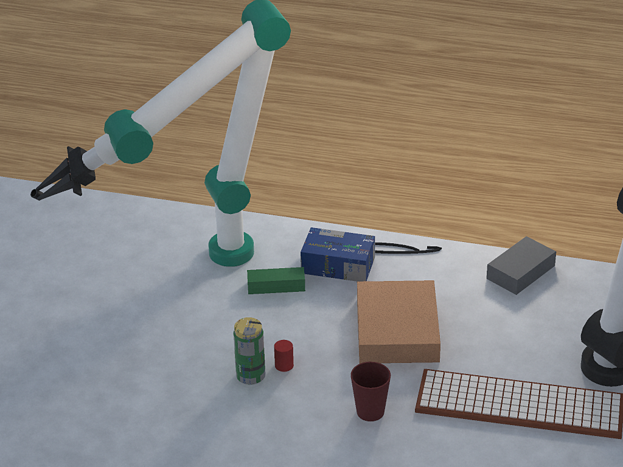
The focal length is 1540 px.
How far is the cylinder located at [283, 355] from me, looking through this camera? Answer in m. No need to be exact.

3.4 meters

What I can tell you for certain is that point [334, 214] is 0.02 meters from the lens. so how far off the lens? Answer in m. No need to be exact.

Roughly 4.9 meters. The 0.02 meters figure must have the wrong number or unit.

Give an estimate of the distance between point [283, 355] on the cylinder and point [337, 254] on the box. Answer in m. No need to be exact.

0.4 meters

